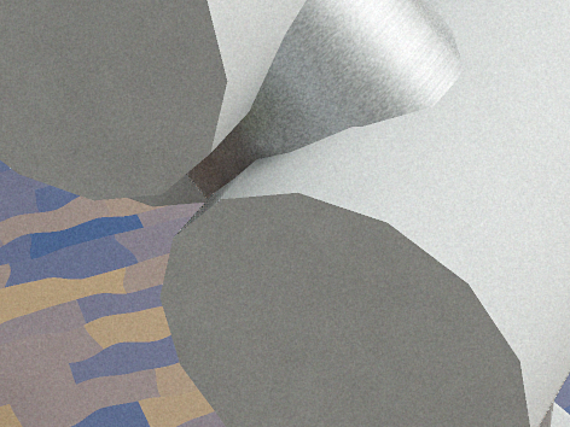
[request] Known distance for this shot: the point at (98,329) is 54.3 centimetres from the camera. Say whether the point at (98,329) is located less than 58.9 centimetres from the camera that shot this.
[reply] Yes.
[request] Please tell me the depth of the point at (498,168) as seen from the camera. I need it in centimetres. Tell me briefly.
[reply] The z-distance from the camera to the point at (498,168) is 34.9 centimetres.
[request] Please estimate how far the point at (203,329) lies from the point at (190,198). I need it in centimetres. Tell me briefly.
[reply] The distance from the point at (203,329) to the point at (190,198) is 3.9 centimetres.
